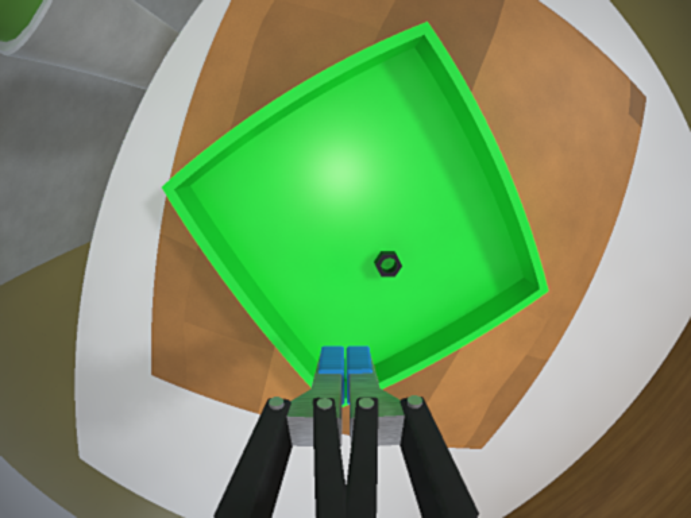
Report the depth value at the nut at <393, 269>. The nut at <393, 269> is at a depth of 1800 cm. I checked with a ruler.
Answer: Roughly 16.5 cm. The 1800 cm figure must have the wrong number or unit.
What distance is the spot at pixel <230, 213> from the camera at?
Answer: About 15.6 cm.
